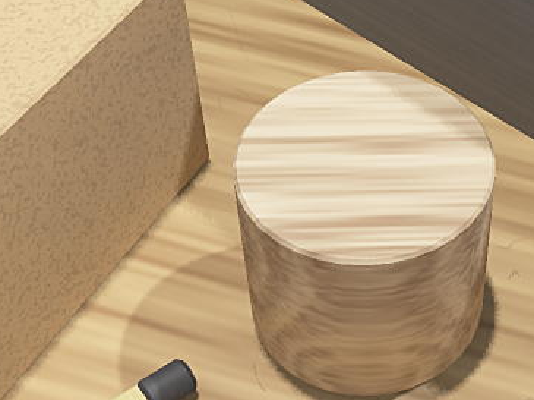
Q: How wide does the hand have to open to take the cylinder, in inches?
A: roughly 2 inches
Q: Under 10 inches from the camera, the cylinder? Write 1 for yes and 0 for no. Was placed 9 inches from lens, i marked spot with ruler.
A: 1
